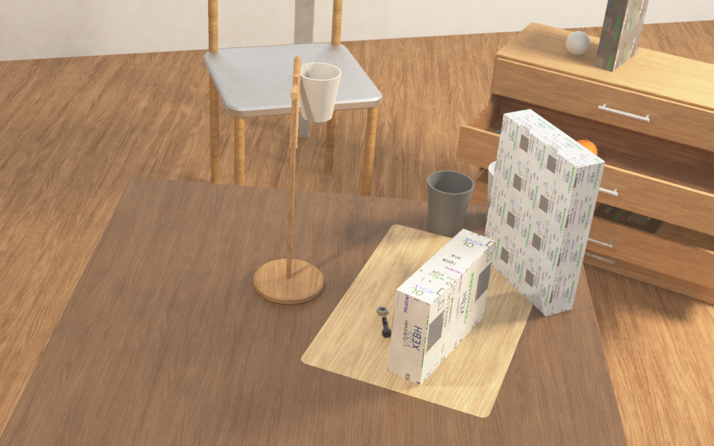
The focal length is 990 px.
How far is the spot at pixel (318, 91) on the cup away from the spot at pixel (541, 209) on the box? Around 0.42 metres
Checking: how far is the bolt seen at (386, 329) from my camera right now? Around 1.6 metres
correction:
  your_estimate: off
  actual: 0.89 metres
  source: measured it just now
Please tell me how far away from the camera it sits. 0.89 metres
